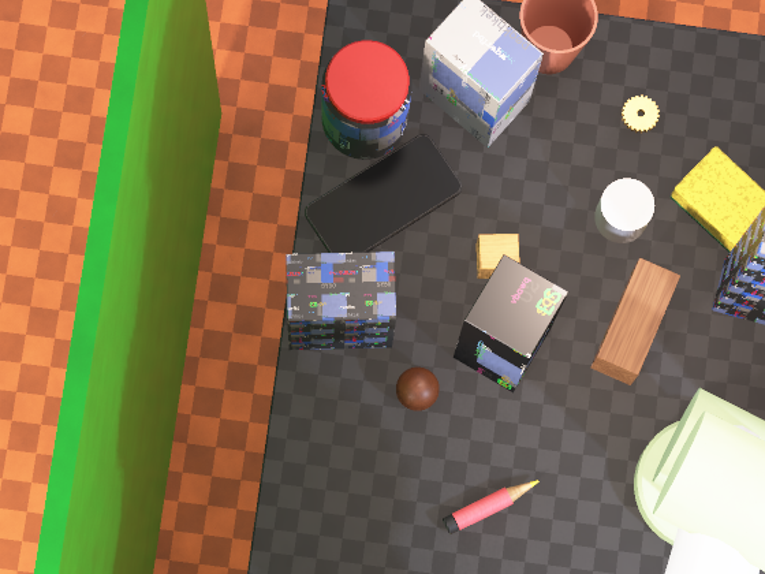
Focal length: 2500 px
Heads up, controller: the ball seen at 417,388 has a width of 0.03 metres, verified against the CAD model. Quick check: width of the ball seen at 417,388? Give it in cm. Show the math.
Physical span ≈ 3.0 cm (as stated)
There's nothing to calculate: the width is 3.0 cm.
